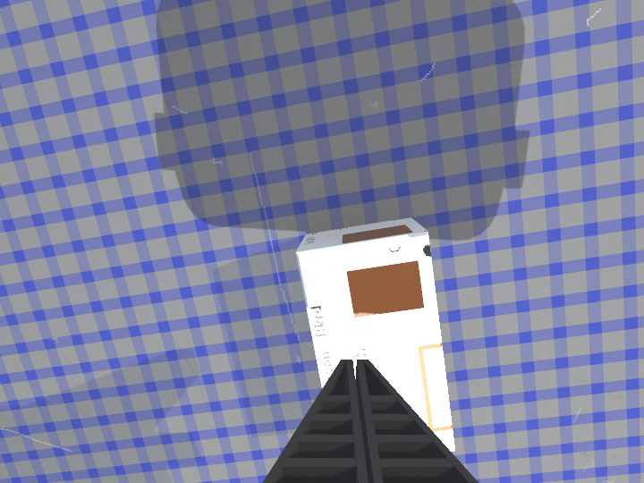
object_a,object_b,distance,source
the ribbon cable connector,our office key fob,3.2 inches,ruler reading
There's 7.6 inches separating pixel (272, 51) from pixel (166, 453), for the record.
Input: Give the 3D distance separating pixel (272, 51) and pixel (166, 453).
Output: 7.6 inches
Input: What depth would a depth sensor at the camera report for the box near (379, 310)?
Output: Approximately 5 inches
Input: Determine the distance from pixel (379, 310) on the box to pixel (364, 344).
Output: Approximately 0.5 inches
